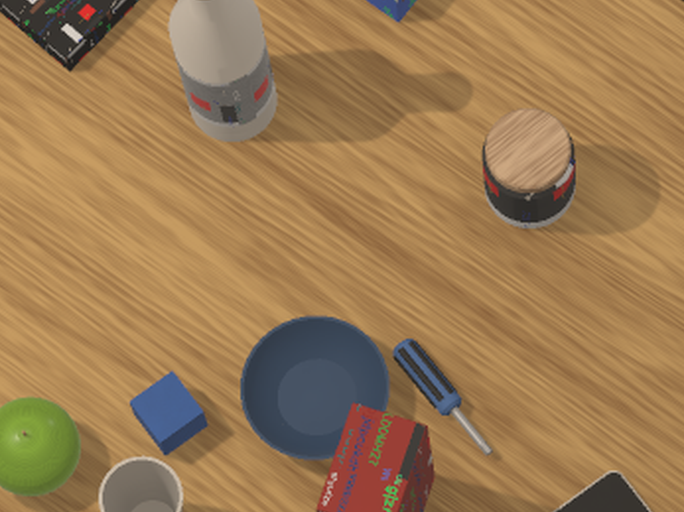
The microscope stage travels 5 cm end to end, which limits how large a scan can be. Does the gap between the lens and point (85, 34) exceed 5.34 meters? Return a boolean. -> false
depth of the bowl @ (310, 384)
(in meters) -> 3.69
